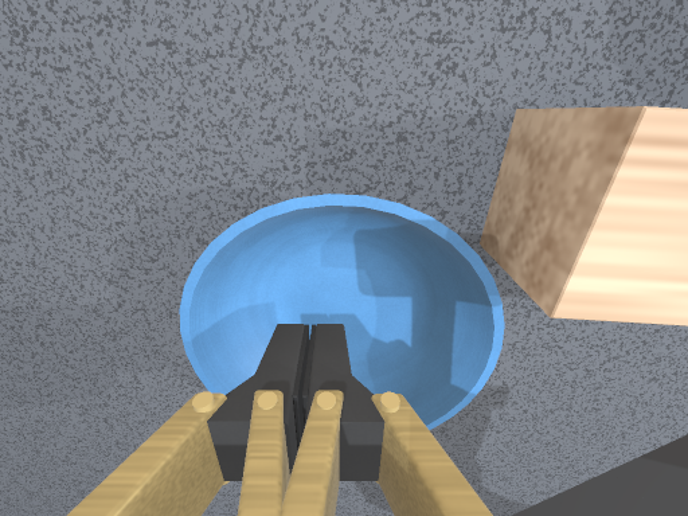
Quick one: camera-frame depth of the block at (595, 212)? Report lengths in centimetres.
It's about 5.9 centimeters away.
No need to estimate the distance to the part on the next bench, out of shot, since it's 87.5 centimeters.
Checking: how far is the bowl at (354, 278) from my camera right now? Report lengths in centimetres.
Approximately 11.4 centimeters.
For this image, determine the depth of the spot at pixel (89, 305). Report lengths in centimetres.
Its depth is about 12.9 centimeters.
